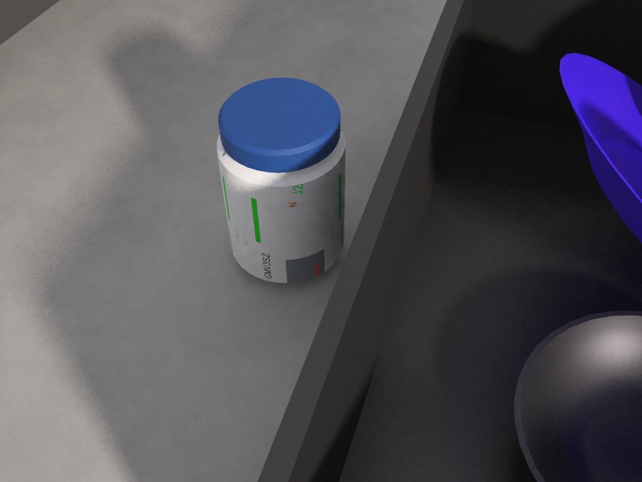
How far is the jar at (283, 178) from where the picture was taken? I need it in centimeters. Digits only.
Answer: 38.2
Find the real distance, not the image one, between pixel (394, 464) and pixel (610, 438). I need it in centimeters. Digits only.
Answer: 10.6
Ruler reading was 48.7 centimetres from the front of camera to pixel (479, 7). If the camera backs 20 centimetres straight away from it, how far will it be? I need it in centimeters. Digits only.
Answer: 68.7
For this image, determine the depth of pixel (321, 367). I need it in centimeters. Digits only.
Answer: 26.7
